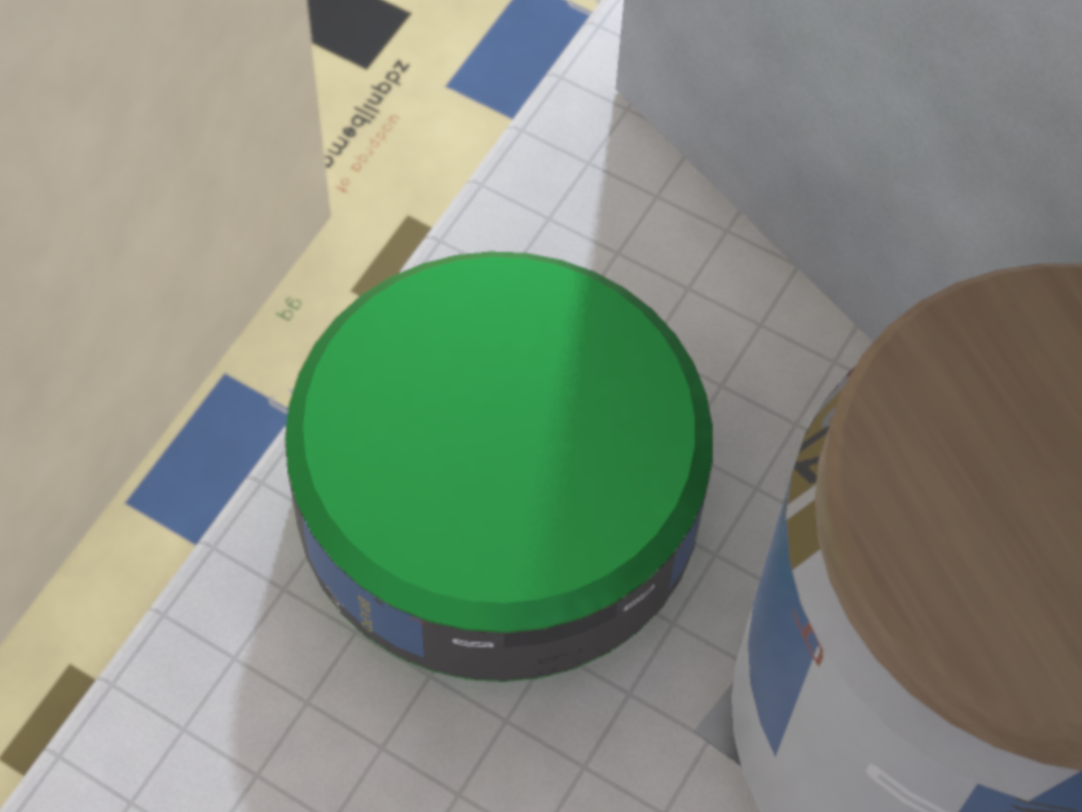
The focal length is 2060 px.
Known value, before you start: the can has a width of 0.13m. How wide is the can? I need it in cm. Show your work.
Physical size = 13.0 cm (your figure)
Answer: 13.0 cm
